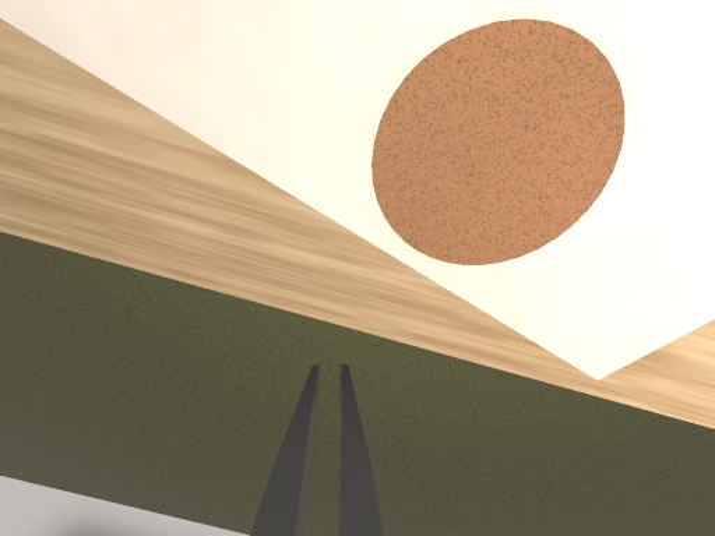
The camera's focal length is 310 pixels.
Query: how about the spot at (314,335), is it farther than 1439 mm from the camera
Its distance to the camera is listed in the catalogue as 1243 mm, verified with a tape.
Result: no
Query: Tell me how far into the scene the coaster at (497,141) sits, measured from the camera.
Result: approximately 92 mm
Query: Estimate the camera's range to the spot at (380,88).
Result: approximately 90 mm
